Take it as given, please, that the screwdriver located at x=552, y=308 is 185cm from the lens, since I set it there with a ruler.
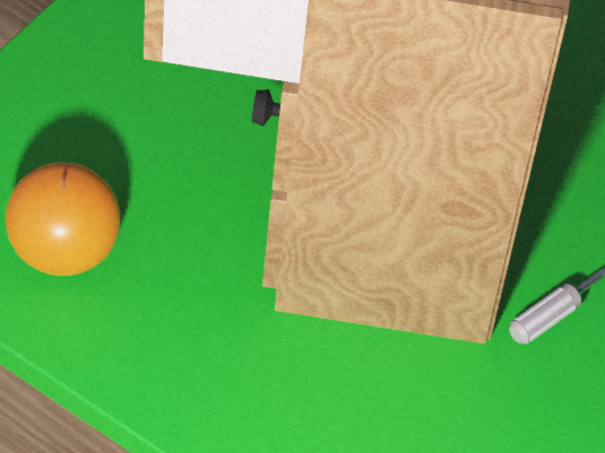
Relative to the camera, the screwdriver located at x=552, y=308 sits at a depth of 185cm.
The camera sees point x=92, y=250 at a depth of 182cm.
